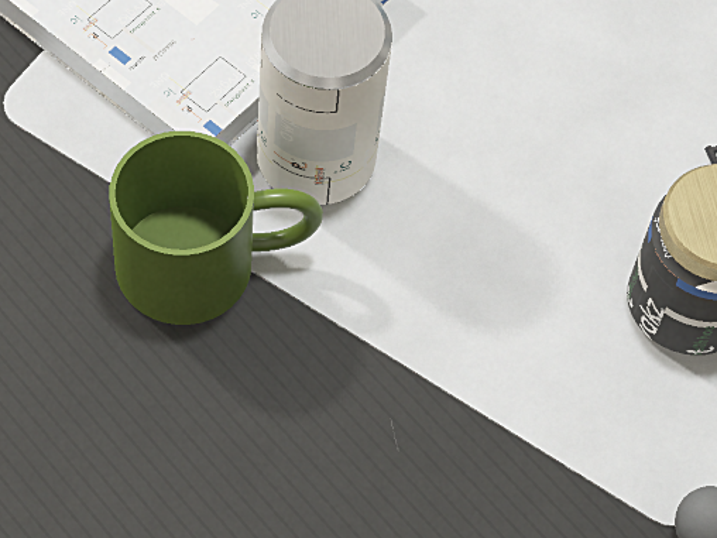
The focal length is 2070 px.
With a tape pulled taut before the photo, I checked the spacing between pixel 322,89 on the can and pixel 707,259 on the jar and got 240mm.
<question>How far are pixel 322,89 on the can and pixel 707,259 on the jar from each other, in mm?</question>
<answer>240 mm</answer>
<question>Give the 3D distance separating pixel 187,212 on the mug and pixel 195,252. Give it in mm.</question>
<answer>Roughly 113 mm</answer>
